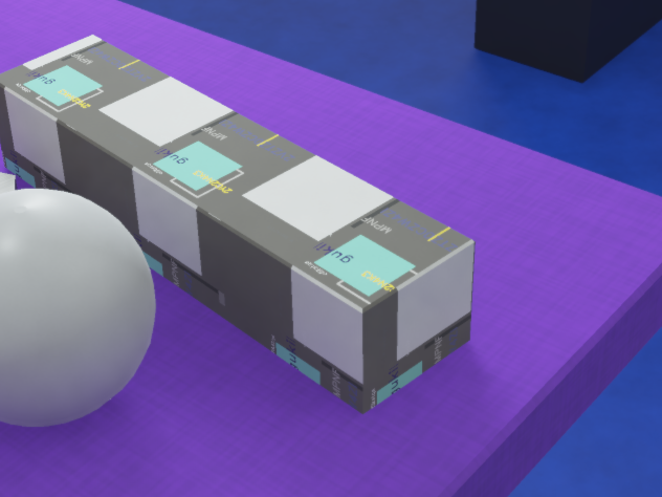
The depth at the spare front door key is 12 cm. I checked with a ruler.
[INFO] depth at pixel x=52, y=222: 36.1 cm
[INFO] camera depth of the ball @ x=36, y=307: 35 cm
